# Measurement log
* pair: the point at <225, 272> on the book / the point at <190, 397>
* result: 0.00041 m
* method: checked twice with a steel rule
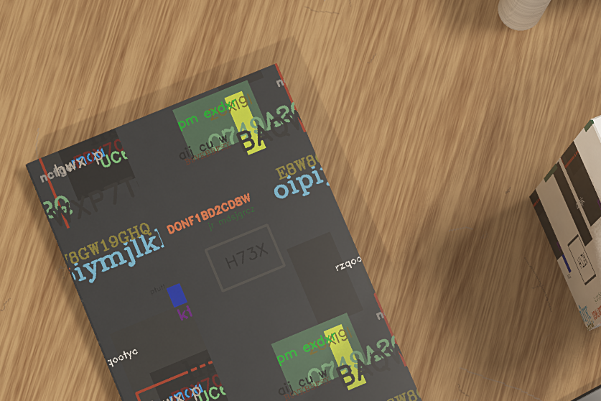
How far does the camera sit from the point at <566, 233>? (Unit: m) 1.22 m
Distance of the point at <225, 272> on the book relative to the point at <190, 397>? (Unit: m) I think there's been a mix-up: it looks like 0.07 m, not 0.00041 m.
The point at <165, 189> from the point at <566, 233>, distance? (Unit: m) 0.21 m
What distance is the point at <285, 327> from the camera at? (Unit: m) 1.25 m
